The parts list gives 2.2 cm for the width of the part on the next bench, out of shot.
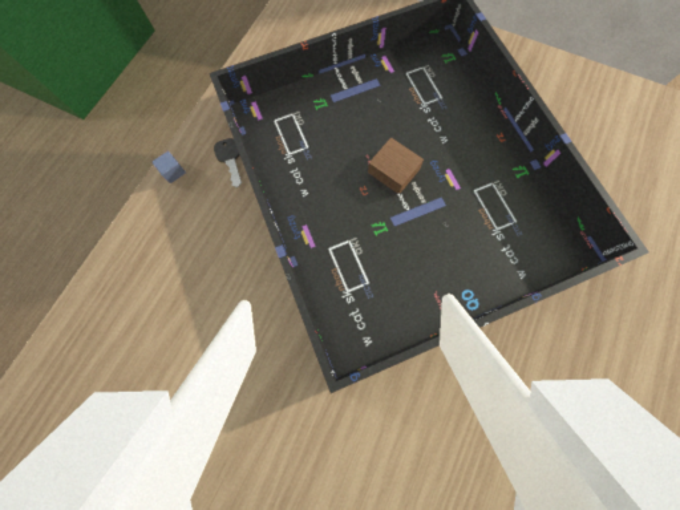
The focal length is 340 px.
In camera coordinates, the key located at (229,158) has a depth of 32.4 cm.
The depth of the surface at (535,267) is 29 cm.
